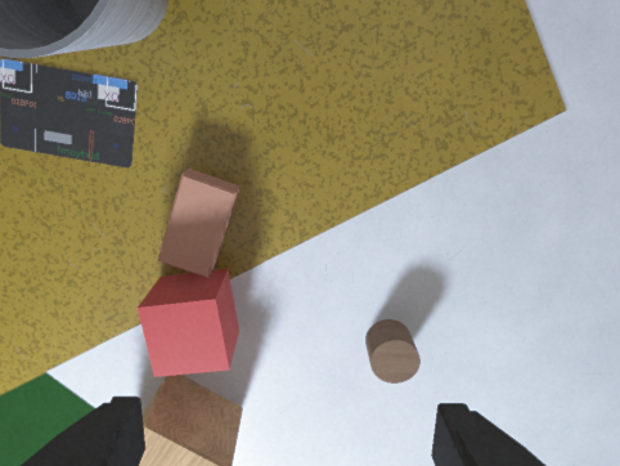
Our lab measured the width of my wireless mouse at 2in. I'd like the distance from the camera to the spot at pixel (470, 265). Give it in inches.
about 12.8in
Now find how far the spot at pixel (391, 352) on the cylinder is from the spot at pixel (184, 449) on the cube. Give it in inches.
about 5.7in
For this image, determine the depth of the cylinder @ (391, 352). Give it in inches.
about 12.2in
